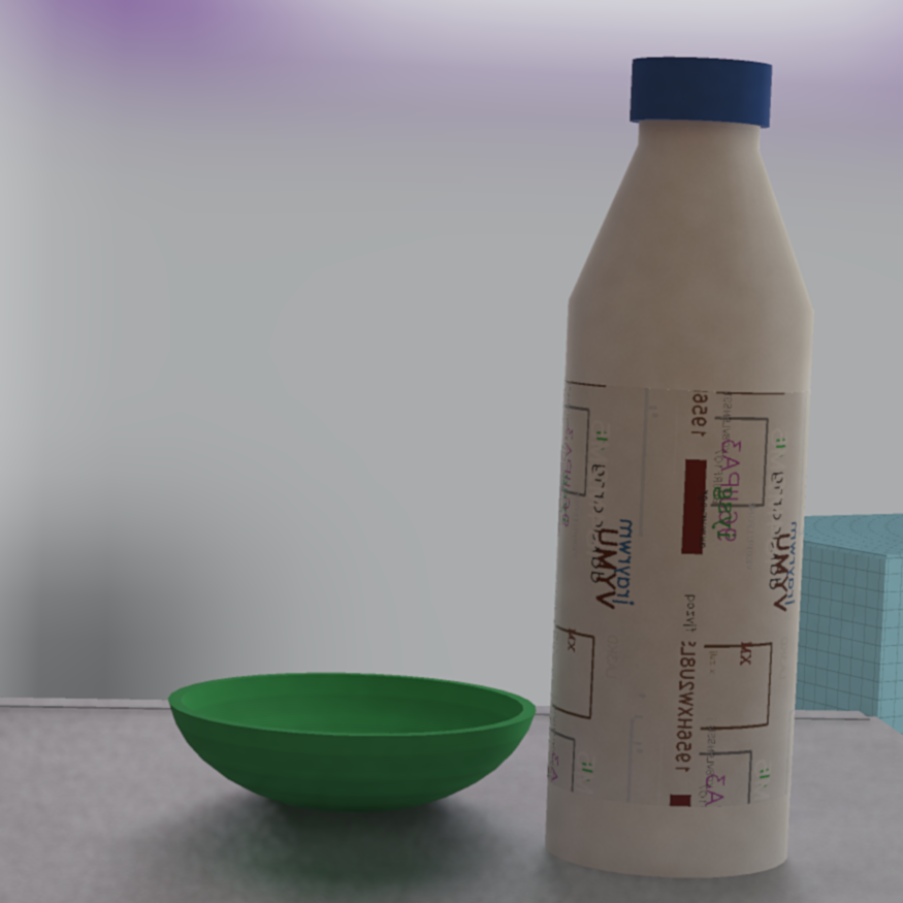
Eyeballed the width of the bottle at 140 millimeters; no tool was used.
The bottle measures 52 millimeters across.
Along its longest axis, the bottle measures 170 millimeters.
